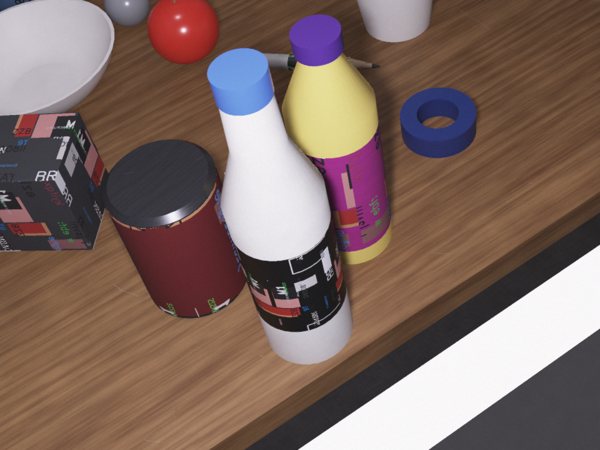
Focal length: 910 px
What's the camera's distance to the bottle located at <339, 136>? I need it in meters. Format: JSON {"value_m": 0.543}
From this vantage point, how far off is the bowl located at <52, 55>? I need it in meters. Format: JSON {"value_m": 0.841}
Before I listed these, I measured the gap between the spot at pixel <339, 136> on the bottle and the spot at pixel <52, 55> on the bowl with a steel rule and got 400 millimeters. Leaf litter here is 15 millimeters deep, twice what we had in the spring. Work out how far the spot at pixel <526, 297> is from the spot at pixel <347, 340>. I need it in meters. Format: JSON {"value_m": 0.351}
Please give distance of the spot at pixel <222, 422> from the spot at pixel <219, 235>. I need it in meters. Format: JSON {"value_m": 0.118}
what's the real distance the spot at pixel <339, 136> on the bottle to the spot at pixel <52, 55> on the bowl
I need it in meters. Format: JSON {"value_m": 0.4}
